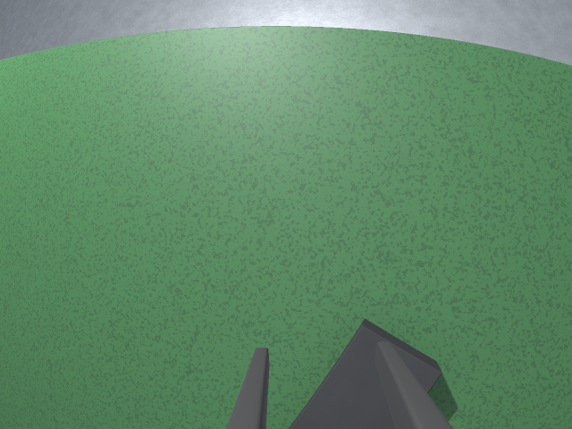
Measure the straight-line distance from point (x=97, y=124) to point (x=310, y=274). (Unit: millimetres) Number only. 302
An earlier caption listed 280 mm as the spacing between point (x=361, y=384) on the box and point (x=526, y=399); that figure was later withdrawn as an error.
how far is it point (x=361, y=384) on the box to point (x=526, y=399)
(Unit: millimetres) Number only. 154
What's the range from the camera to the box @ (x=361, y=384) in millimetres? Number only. 253
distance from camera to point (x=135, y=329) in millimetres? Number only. 347
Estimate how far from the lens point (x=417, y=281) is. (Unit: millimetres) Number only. 285
